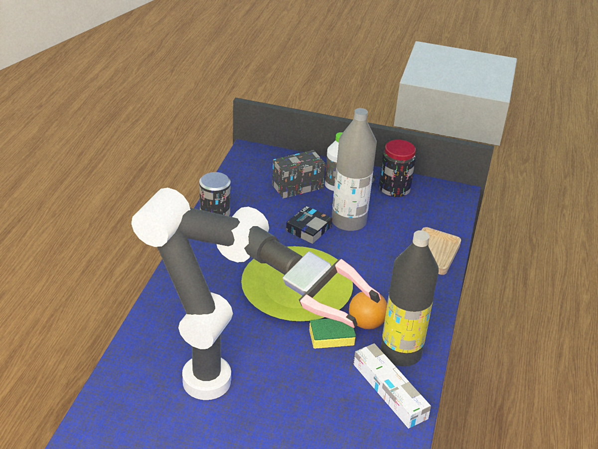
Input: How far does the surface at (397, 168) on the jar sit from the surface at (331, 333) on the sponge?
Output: roughly 56 centimeters
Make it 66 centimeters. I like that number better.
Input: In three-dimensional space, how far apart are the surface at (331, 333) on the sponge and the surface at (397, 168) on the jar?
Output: roughly 56 centimeters
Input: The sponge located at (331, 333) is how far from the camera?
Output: roughly 186 centimeters
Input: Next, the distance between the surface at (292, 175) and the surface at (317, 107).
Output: roughly 163 centimeters
